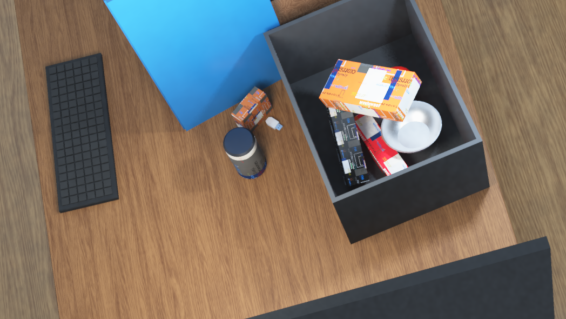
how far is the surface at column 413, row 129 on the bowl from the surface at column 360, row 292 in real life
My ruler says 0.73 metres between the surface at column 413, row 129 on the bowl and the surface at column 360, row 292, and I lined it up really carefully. 0.73 metres
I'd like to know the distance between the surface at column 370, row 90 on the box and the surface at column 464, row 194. 0.29 metres
